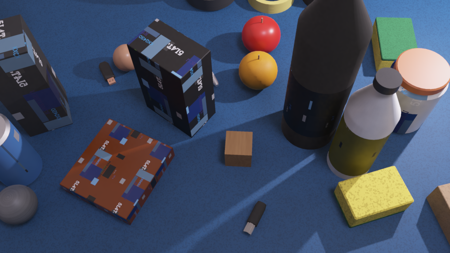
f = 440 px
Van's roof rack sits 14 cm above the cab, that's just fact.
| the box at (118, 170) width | 12.2 cm |
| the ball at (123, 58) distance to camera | 74.6 cm |
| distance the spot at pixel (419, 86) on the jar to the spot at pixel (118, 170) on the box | 44.7 cm |
